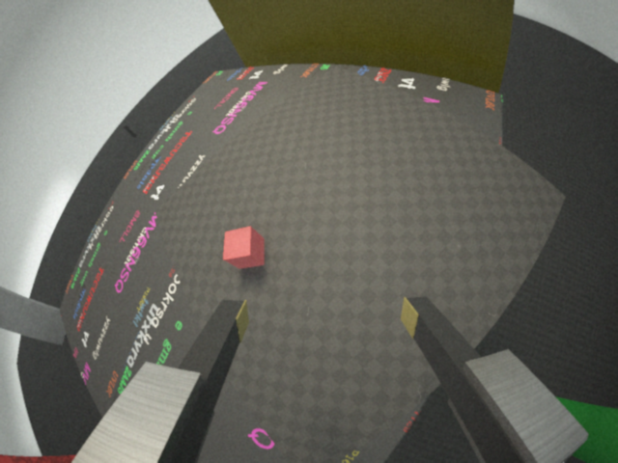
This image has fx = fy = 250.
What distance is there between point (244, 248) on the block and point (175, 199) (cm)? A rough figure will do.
21 cm

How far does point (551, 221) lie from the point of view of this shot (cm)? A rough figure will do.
19 cm

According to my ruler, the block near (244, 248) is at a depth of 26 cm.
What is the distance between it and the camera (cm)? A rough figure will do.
26 cm

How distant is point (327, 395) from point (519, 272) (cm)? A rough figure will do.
23 cm

